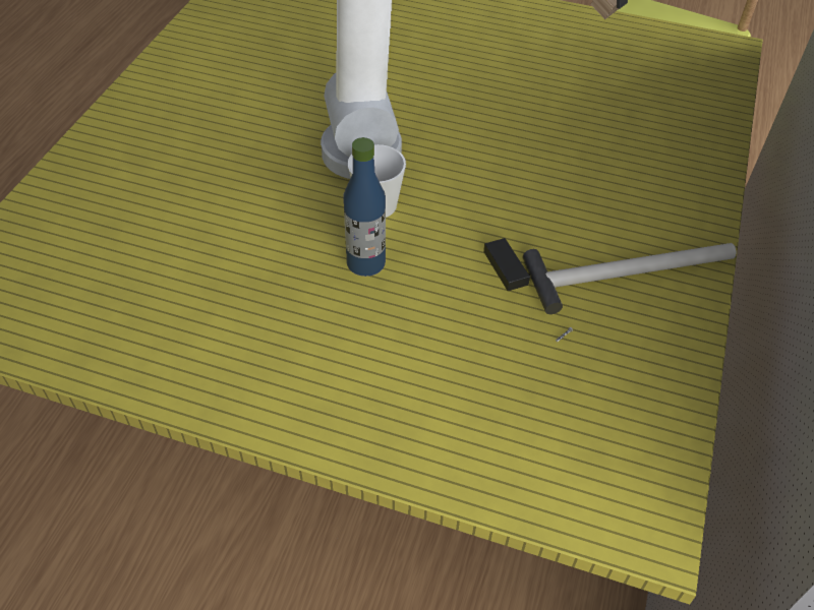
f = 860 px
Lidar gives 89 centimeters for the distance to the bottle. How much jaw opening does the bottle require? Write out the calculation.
Depth = 89.0 cm (your figure)
Edges: (344, 206), (385, 206)
Size in the image = 385 - 344 = 41 px
True size = depth * size in the image / focal length = 89.0 * 41 / 860 = 4.2 cm
